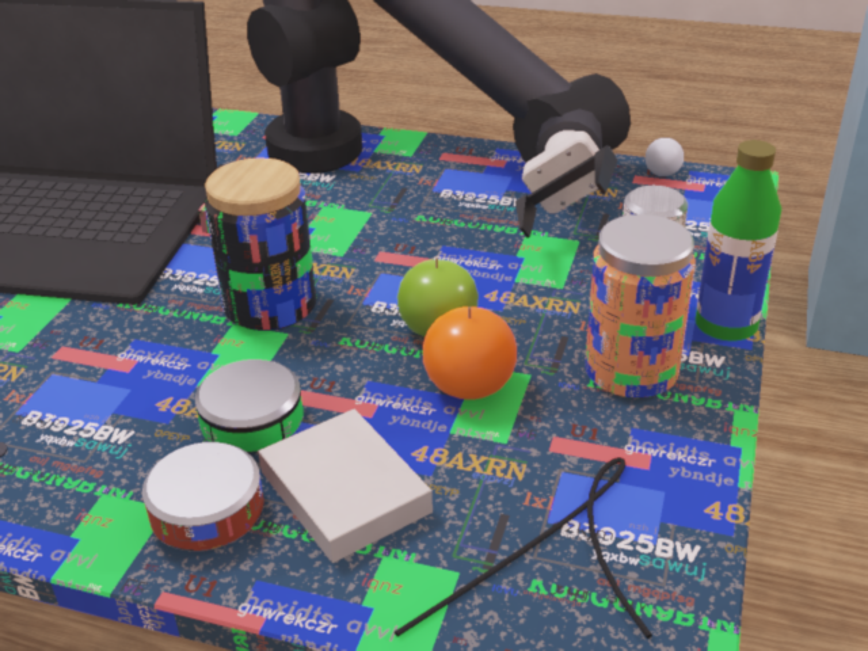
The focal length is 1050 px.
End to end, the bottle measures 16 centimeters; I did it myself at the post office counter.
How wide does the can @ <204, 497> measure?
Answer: 7.2 centimeters
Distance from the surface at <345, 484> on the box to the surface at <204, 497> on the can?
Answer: 9 centimeters
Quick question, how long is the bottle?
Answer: 16 centimeters
